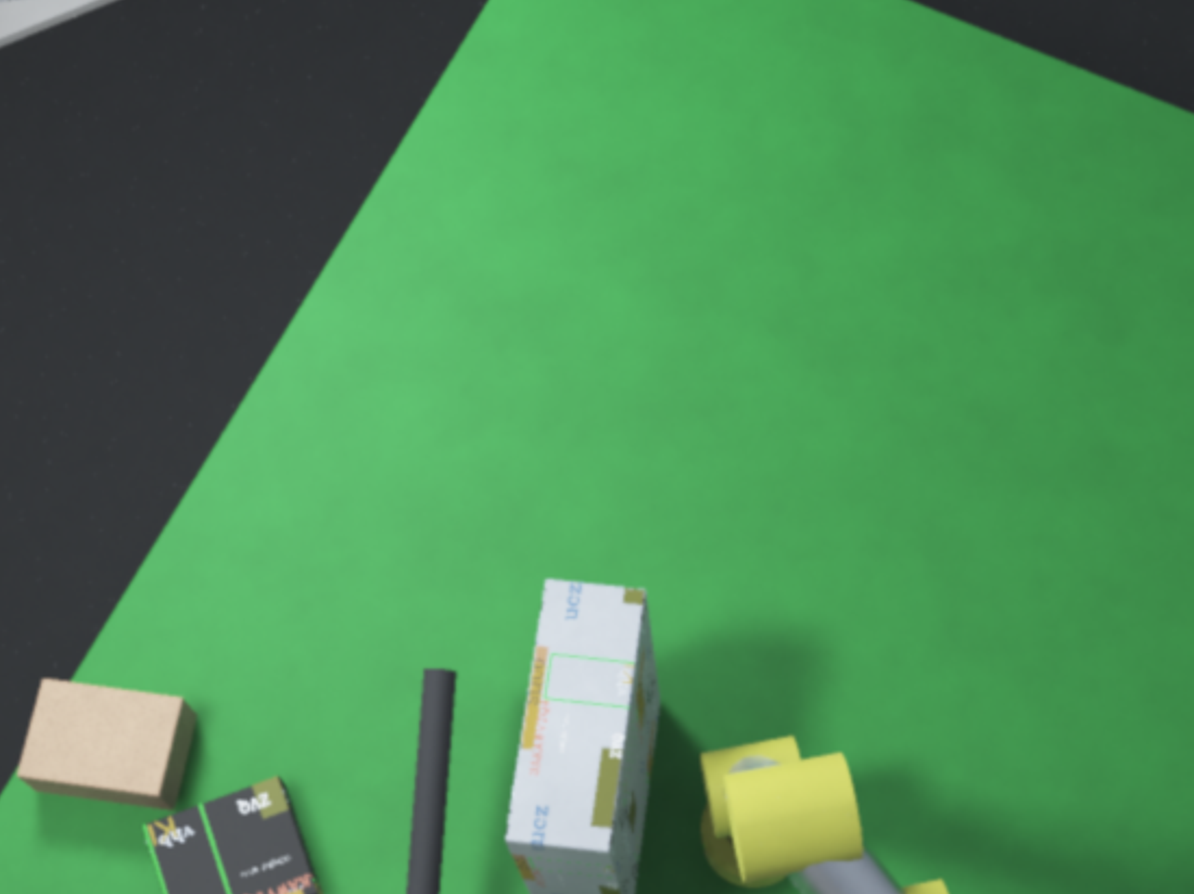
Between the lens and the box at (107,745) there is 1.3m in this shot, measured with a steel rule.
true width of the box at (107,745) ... 0.1m
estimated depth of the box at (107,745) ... 1.3m
